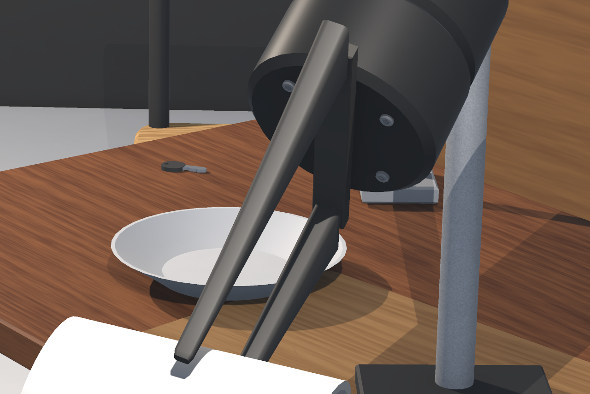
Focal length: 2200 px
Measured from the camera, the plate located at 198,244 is 1.72 meters away.
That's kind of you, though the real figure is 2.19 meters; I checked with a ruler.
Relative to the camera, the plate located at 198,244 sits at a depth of 2.19 meters.
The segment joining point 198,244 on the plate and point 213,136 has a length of 0.41 meters.
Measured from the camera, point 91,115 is 5.94 meters away.
